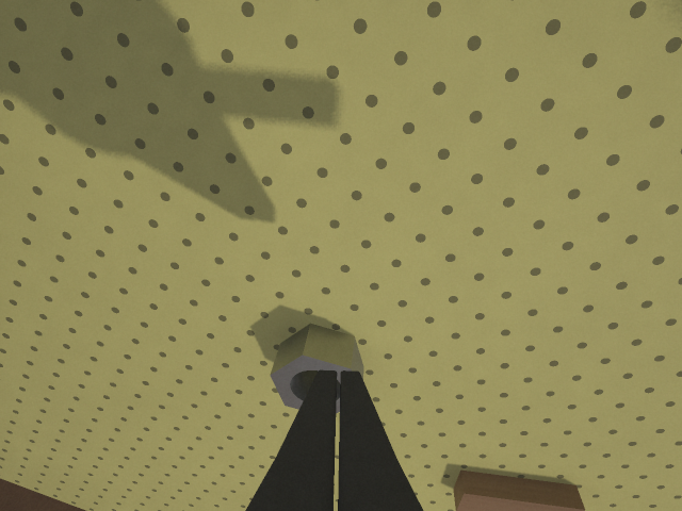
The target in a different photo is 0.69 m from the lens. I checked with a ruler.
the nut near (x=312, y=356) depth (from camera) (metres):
0.175
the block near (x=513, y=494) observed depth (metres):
0.234
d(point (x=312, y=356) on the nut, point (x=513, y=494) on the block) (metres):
0.16
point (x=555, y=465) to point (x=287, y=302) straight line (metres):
0.186
